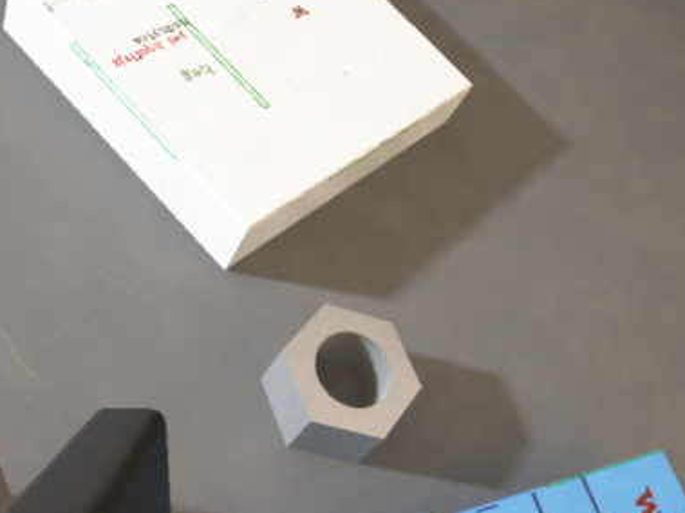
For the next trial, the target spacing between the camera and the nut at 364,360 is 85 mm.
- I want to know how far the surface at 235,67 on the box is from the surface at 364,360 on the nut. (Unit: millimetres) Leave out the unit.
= 109
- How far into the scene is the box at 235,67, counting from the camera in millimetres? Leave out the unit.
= 308
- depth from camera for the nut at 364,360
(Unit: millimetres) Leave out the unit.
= 285
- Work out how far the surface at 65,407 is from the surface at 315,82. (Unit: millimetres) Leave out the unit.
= 138
